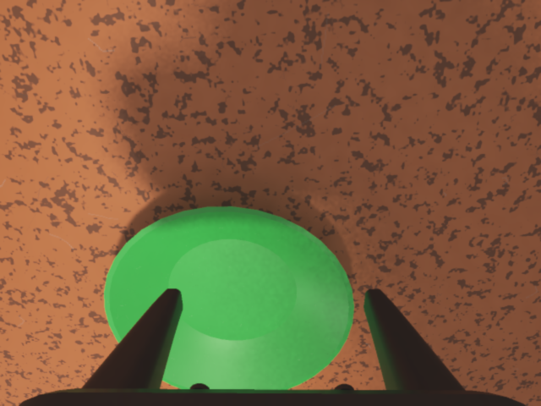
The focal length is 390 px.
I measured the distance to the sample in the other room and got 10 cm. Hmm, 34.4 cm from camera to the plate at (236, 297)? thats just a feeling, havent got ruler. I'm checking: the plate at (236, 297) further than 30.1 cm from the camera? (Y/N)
N
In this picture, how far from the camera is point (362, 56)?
18.5 cm
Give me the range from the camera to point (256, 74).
18.9 cm
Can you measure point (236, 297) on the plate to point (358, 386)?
12.3 cm
